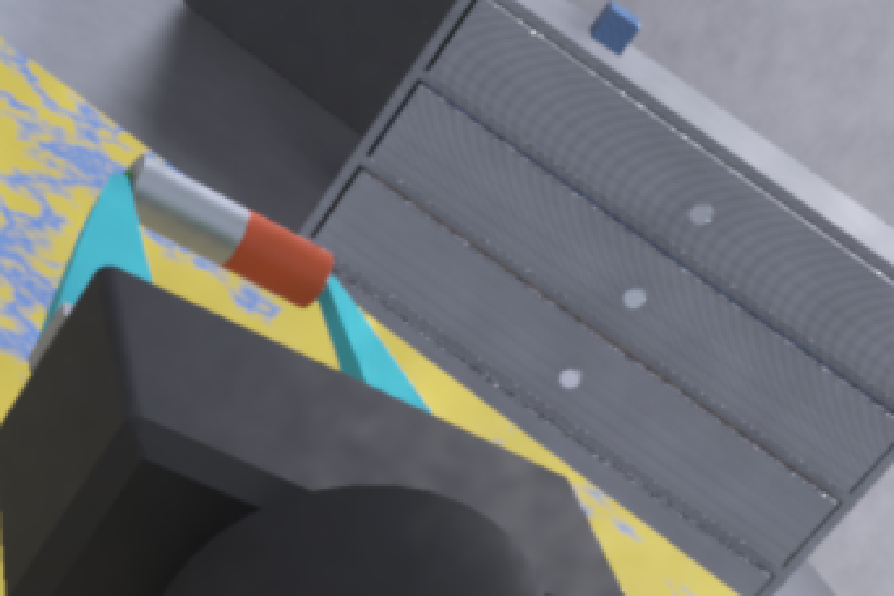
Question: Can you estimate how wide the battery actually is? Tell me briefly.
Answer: Approximately 1.4 cm.

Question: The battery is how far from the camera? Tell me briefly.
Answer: 45.7 cm from the camera.

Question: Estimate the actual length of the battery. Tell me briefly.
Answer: About 5 cm, I think.

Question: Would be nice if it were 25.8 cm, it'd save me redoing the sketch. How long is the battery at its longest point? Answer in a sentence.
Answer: I make the battery about 5 cm.

